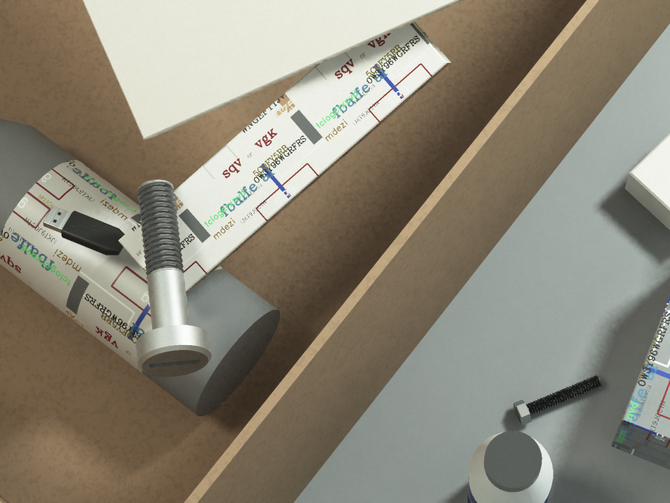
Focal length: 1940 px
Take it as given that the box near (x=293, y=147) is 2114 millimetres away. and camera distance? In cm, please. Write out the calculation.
Depth ≈ 211.4 cm (given)
So the depth is 211.4 cm.
